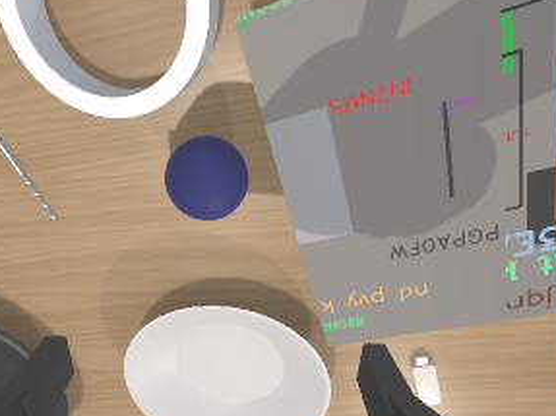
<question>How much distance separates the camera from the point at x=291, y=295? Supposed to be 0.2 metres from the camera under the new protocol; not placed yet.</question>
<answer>Somewhere near 0.264 metres.</answer>
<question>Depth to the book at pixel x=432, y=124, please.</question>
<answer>Around 0.19 metres.</answer>
